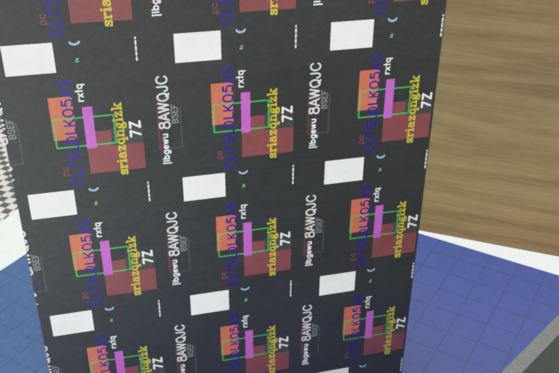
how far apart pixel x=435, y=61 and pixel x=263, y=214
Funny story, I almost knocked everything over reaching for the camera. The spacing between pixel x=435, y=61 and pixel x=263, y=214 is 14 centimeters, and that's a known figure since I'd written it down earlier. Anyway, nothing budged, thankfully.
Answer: 14 centimeters
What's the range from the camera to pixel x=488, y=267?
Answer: 74.1 centimeters
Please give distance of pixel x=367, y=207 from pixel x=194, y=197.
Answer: 11.4 centimeters
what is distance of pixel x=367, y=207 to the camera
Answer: 49.4 centimeters
